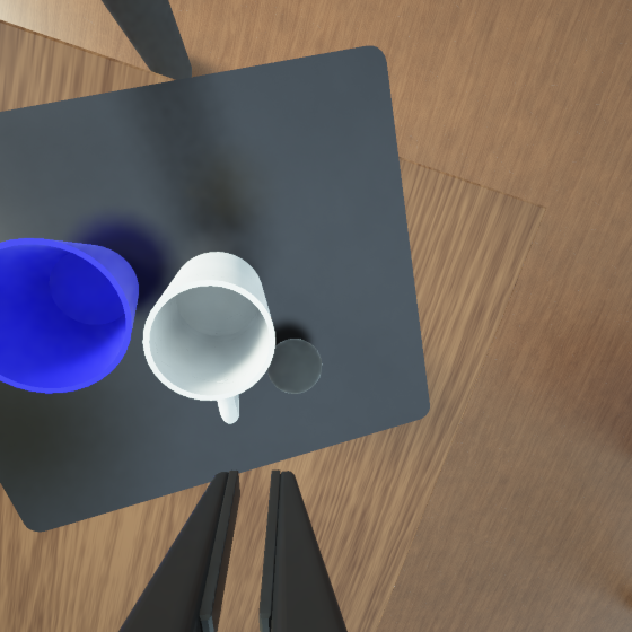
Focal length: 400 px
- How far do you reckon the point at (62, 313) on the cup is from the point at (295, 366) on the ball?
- about 17 centimetres
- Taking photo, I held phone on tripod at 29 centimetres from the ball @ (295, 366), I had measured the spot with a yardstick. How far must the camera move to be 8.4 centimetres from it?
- 20.6 centimetres
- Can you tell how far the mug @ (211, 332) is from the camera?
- about 30.9 centimetres
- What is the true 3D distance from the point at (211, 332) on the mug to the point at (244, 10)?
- about 96.4 centimetres
